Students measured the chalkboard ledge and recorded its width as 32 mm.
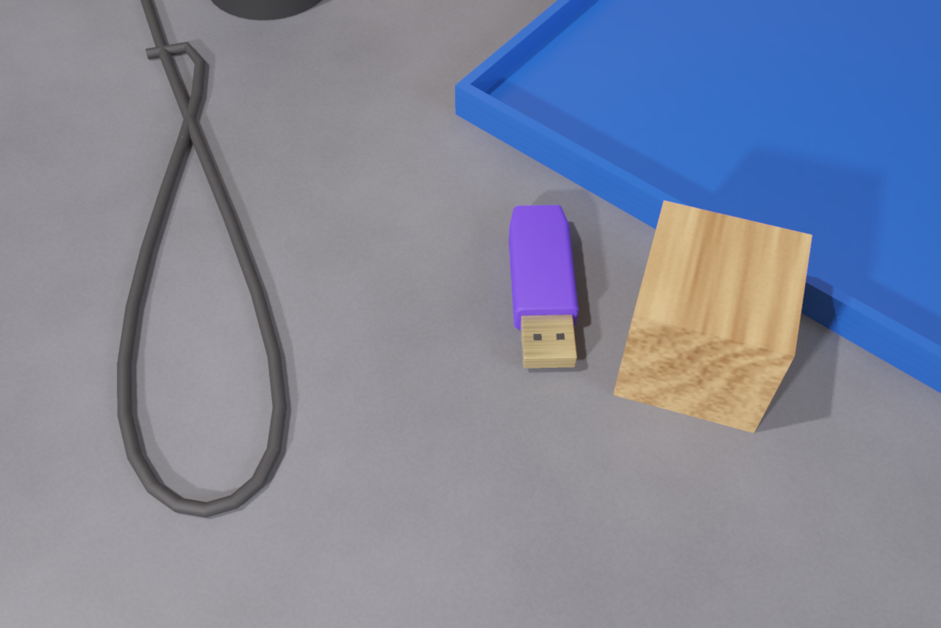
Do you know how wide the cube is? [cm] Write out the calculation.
Distance from the camera ≈ 19.2 cm
Edge pixels: (638, 297), (797, 337)
Size in the image = sqrt((797 - 638)^2 + (337 - 297)^2) = 164 px
Focal length ≈ 950 px
Actual size = distance from the camera * size in the image / focal length = 19.2 * 164 / 950 = 3.3 cm
